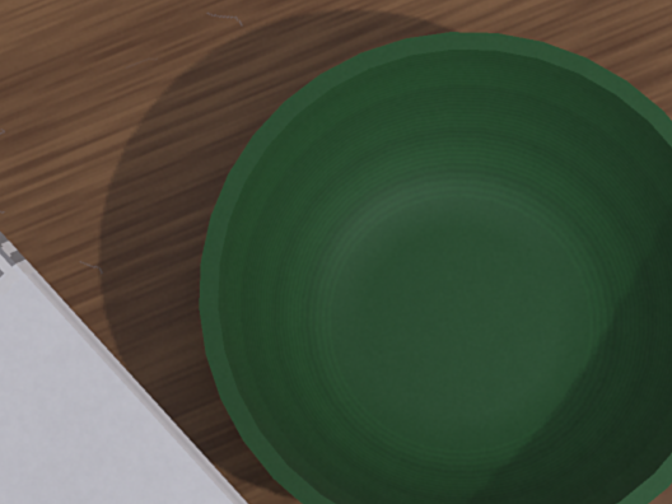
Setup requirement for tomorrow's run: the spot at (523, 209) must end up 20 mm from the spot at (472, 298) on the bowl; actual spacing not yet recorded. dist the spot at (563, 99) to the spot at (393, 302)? about 45 mm
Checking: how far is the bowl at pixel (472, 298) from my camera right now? about 318 mm
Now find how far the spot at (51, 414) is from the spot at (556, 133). about 193 mm
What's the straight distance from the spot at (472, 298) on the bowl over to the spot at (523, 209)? about 18 mm
